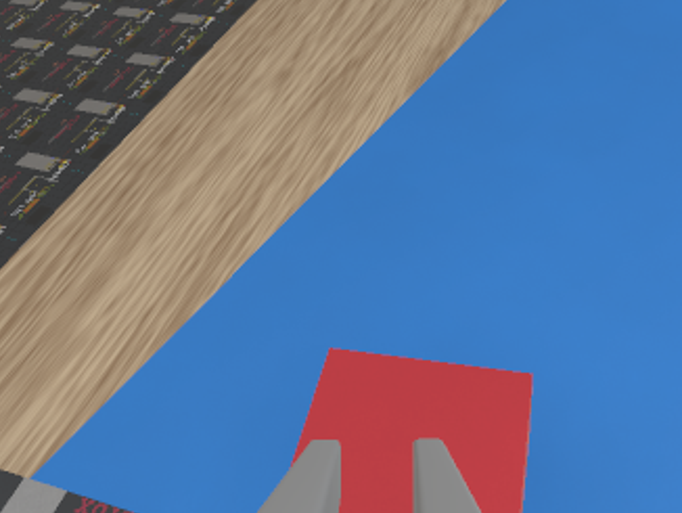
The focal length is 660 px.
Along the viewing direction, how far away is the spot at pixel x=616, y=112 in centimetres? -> 24.6
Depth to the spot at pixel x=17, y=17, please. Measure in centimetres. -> 222.6
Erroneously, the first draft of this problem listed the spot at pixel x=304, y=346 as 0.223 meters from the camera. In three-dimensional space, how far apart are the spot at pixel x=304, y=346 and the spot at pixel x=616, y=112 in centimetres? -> 15
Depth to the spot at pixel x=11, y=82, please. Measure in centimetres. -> 196.1
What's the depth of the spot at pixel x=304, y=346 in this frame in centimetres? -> 20.5
